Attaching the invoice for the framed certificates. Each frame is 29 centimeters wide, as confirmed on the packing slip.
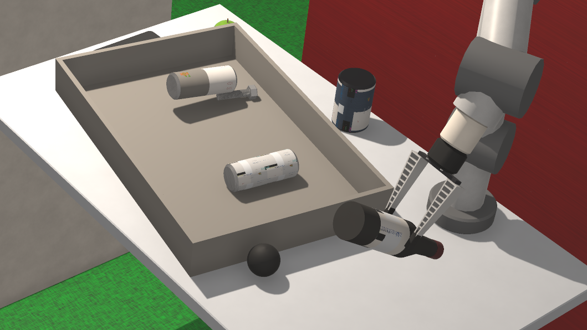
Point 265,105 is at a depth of 267 centimeters.
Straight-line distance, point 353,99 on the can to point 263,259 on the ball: 48 centimeters.
